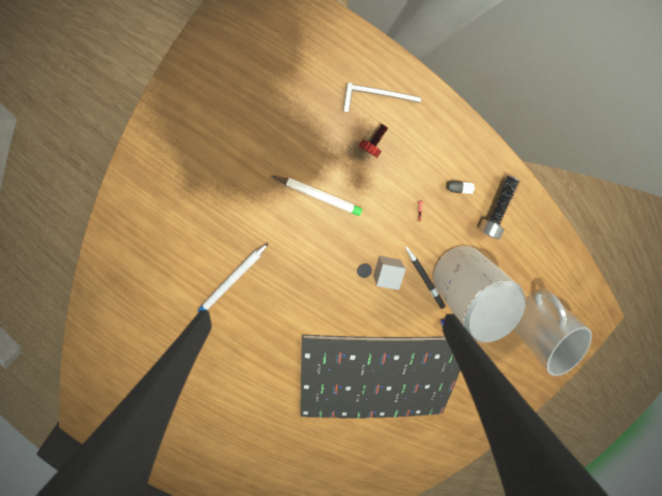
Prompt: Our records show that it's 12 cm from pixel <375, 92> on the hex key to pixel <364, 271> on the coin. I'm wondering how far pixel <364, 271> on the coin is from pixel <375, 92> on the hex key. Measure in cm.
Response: 12 cm

